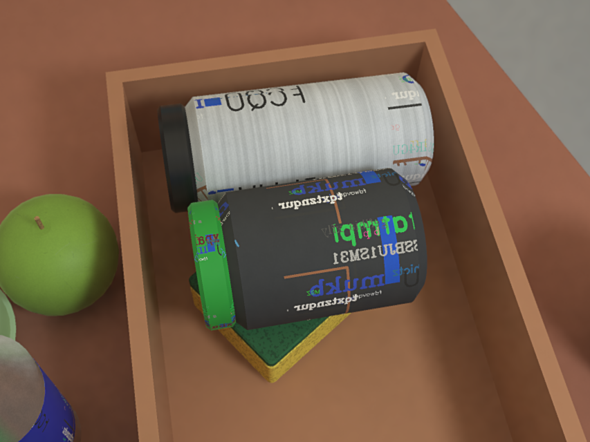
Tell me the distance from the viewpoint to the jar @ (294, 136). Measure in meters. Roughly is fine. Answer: 0.41 m.
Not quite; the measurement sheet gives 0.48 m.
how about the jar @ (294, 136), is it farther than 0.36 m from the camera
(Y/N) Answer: Y.
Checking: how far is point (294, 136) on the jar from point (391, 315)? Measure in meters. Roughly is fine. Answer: 0.15 m.
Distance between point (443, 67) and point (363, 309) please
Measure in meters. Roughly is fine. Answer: 0.19 m.
